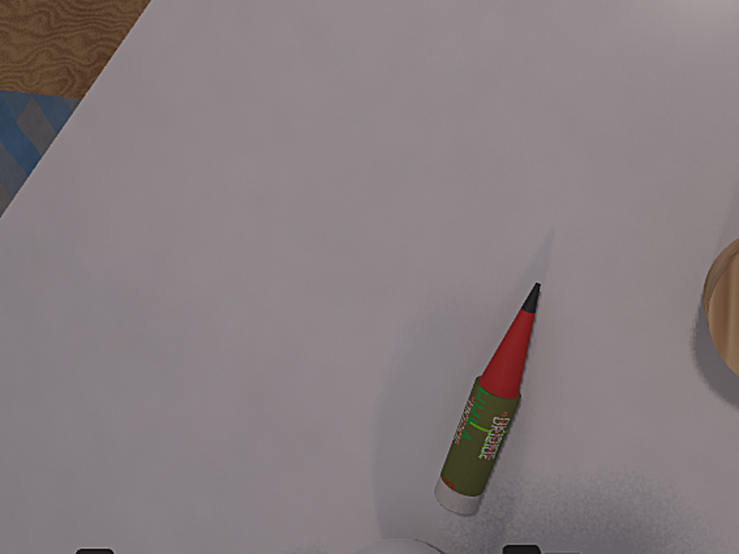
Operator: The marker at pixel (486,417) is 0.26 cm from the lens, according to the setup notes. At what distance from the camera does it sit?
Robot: That 0.26 cm doesn't fit this picture. I'd estimate 22 cm.
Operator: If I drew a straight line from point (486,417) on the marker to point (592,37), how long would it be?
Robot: approx 13 cm
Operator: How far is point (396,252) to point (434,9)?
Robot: ~9 cm
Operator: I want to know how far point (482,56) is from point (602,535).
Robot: Looks like 17 cm.
